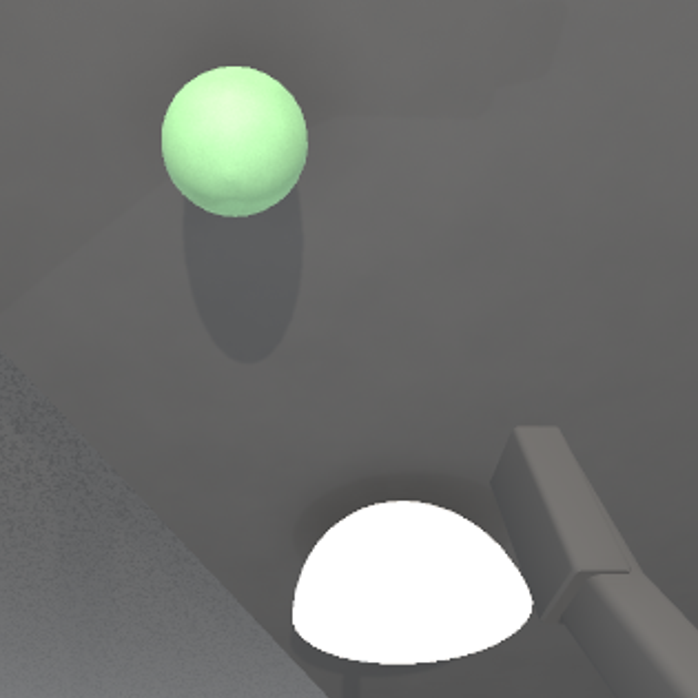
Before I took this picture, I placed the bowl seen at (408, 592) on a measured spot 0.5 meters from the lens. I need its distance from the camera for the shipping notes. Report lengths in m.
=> 0.5 m
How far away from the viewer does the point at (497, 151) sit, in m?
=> 0.261 m
